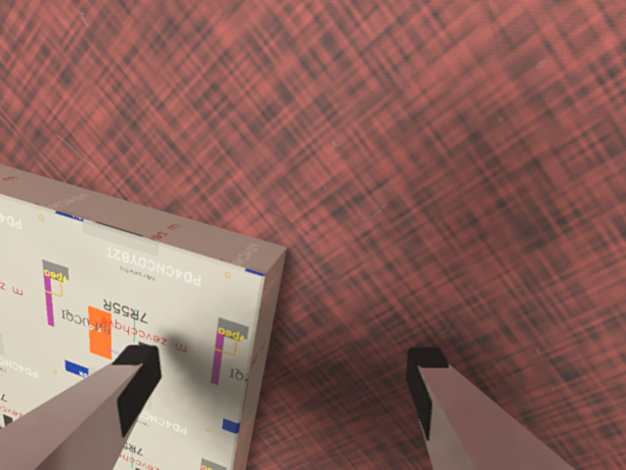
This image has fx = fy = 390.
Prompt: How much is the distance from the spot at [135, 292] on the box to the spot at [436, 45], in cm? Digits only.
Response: 11

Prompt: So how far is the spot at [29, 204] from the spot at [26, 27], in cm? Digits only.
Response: 5.5

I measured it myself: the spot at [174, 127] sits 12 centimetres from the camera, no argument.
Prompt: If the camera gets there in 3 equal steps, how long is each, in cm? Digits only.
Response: 4

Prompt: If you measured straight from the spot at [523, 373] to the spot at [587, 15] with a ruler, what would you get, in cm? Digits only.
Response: 9.7

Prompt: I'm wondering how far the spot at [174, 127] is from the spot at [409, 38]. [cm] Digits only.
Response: 7.2

